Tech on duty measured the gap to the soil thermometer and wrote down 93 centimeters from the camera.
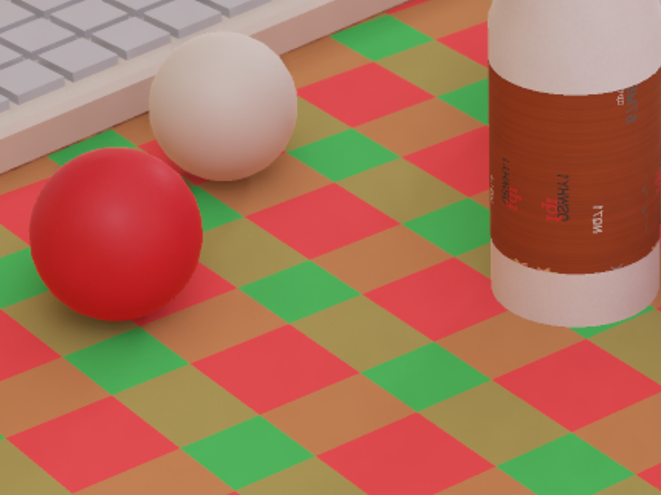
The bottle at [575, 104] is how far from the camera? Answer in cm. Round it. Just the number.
72

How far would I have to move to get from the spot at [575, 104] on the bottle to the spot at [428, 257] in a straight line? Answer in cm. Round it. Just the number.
8

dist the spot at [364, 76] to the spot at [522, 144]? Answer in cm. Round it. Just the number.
15

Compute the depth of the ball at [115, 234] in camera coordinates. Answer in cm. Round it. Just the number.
73

